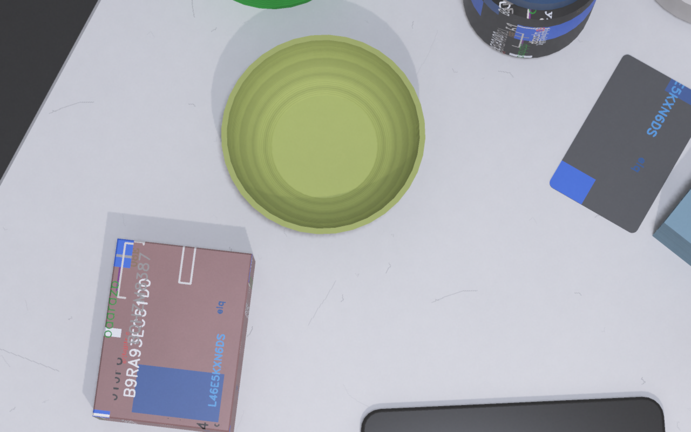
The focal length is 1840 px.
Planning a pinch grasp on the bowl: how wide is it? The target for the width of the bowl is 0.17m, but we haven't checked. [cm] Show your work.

Depth ≈ 96.9 cm
Endpoints: (228, 172), (417, 96)
Size in pixels = sqrt((417 - 228)^2 + (172 - 96)^2) = 204 px
True size = depth * size in pixels / focal length = 96.9 * 204 / 1840 = 10.7 cm
